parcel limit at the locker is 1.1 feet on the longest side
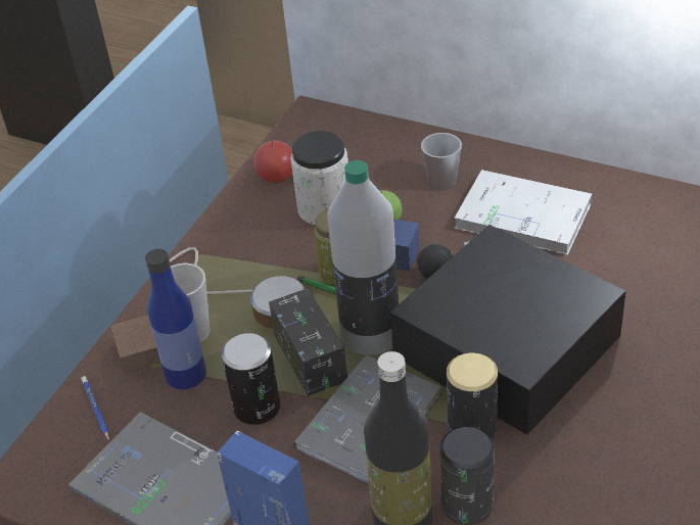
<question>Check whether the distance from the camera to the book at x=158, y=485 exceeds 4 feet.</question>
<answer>yep</answer>
